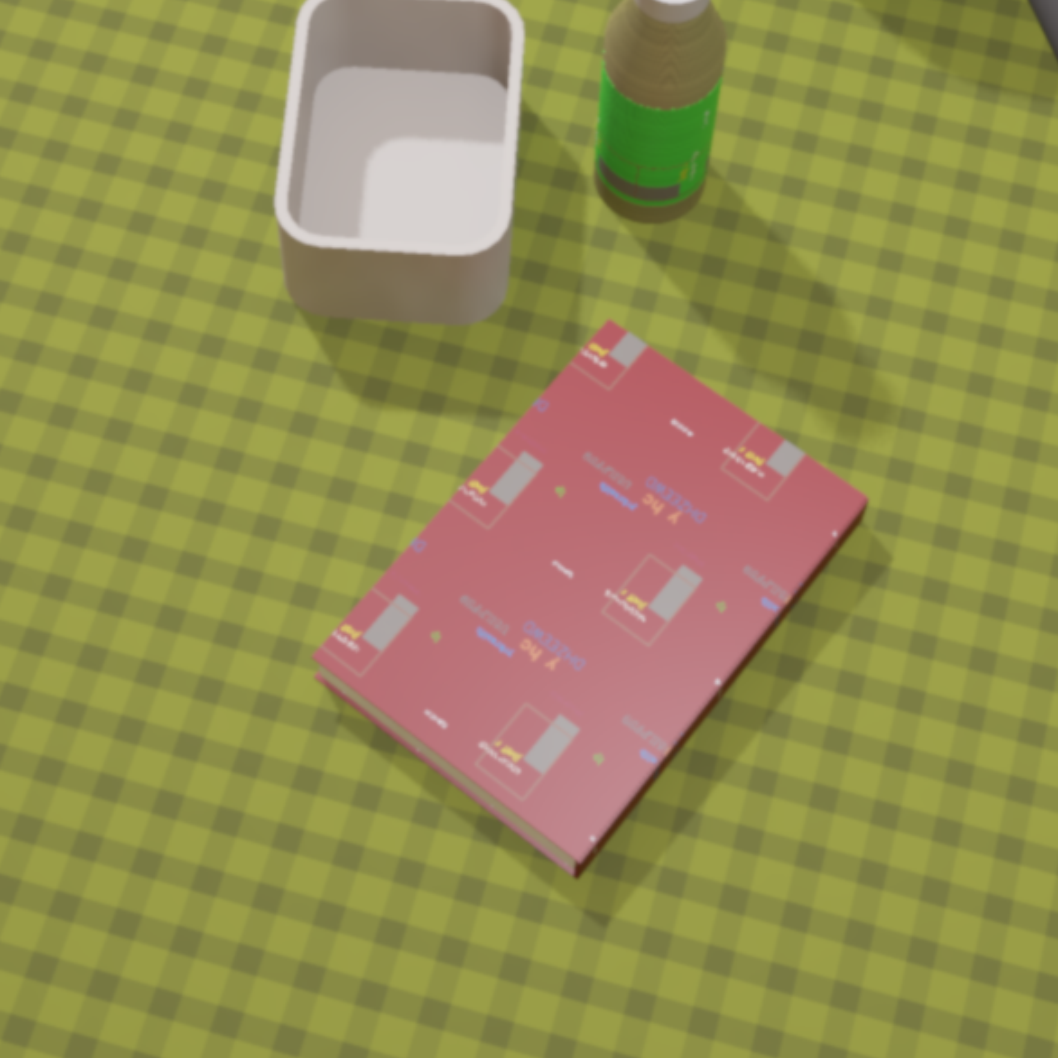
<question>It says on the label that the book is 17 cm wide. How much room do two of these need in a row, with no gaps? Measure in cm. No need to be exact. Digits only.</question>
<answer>34</answer>
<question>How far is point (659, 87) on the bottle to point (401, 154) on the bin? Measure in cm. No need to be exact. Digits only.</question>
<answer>19</answer>
